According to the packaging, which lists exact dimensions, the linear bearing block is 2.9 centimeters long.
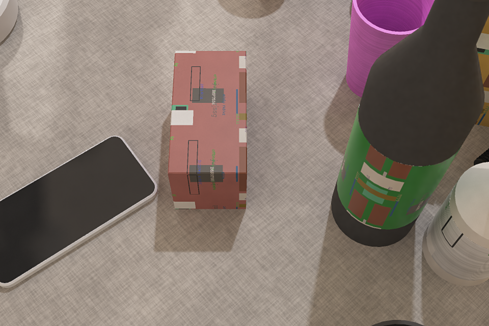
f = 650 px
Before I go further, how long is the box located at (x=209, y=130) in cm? 14 centimeters
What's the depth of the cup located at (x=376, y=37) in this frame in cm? 55.1 centimeters
